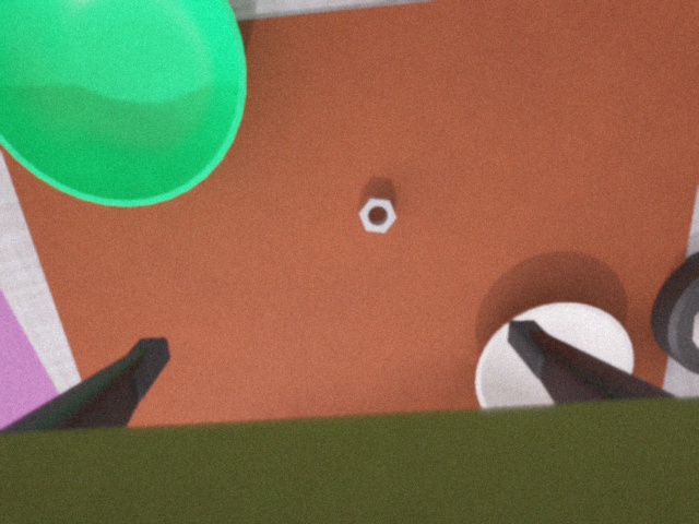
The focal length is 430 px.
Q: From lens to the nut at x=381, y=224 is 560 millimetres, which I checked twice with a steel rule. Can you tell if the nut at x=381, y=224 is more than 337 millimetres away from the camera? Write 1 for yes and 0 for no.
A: 1
